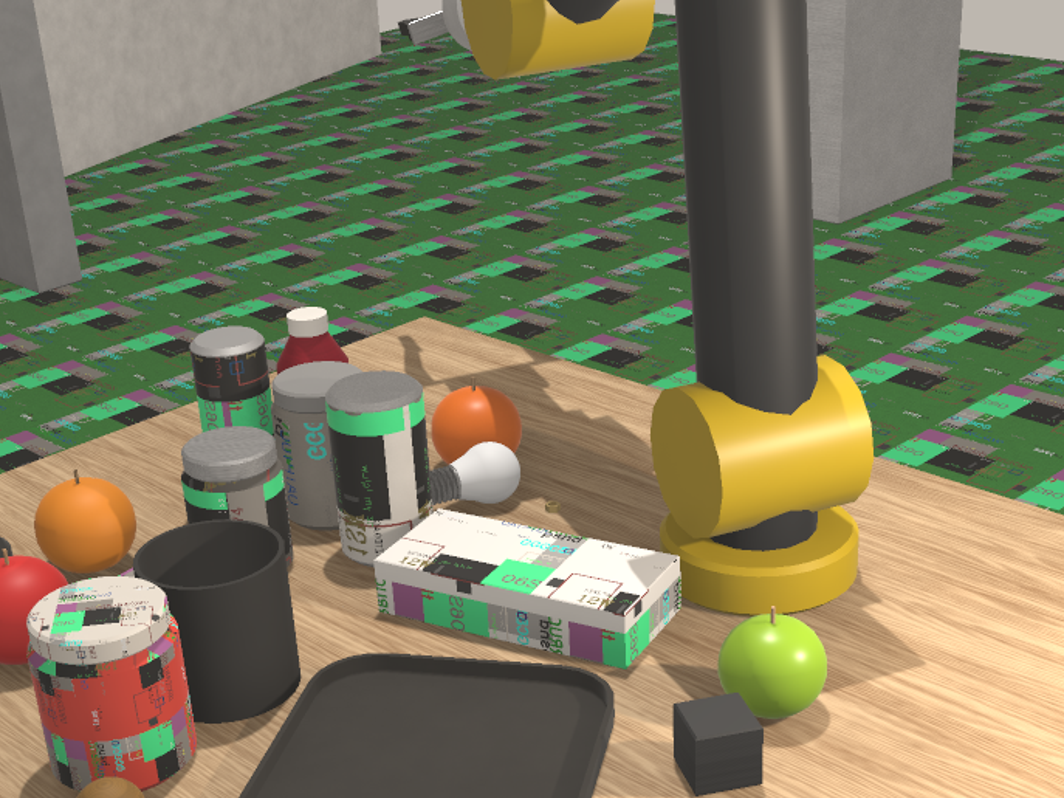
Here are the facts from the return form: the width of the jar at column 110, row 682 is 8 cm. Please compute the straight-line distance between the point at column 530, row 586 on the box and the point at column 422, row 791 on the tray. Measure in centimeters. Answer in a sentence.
I get 17 cm.
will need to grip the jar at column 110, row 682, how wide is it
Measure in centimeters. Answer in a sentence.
The answer is 8 cm.
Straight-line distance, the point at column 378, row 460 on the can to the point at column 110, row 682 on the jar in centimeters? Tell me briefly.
Straight line: 28 cm.
